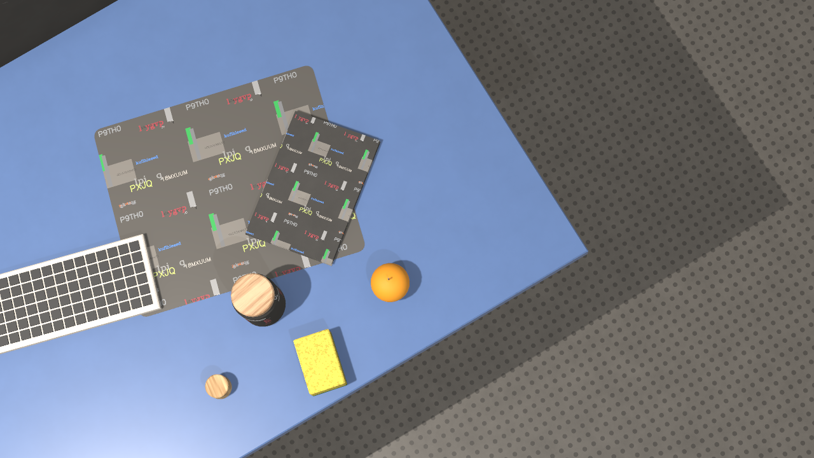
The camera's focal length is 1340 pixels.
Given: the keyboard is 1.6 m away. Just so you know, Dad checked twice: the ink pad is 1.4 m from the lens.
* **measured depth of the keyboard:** 1.6 m
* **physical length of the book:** 0.16 m
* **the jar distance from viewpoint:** 1.52 m
